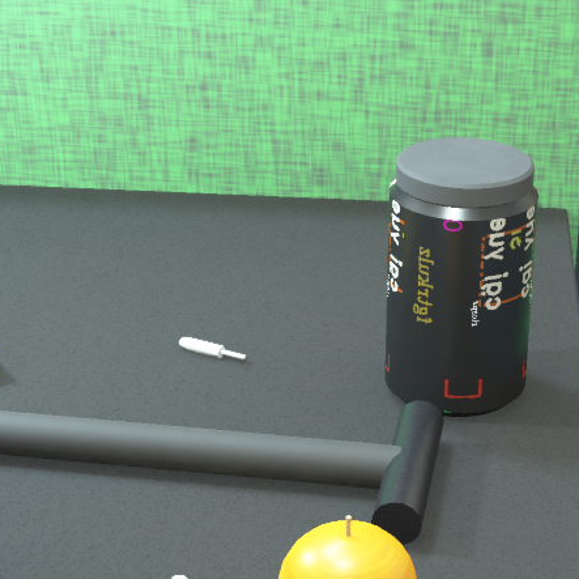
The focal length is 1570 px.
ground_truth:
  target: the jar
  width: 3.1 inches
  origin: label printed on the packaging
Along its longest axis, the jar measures 6.1 inches.
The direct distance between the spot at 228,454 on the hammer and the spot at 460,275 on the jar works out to 6.1 inches.
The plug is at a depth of 36.5 inches.
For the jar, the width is 3.1 inches.
